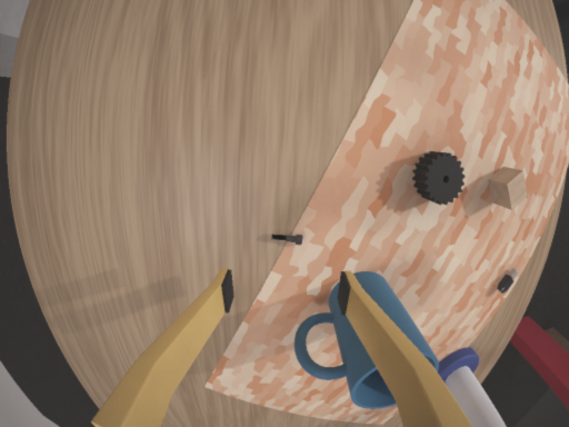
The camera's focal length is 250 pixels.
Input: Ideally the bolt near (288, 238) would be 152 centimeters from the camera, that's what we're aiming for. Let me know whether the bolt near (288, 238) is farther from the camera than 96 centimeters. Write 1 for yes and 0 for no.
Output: 0
